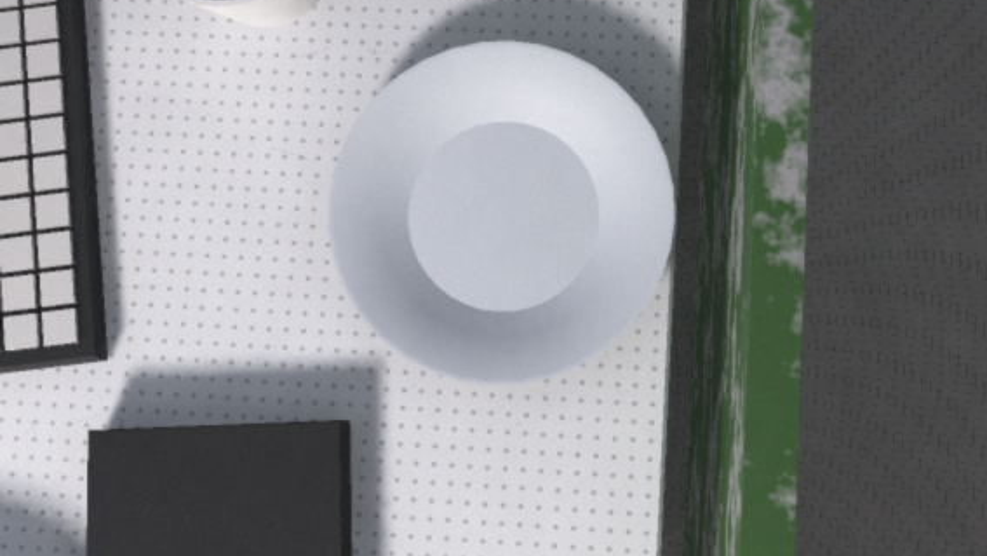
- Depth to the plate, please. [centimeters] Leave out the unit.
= 72.9
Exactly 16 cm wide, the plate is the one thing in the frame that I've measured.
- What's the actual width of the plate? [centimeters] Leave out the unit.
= 16
